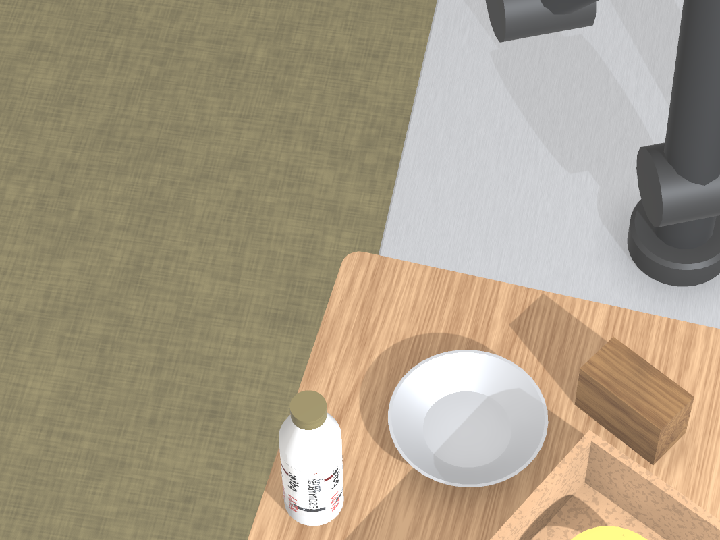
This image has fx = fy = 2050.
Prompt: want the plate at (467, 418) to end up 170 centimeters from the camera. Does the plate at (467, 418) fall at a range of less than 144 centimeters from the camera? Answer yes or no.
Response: no

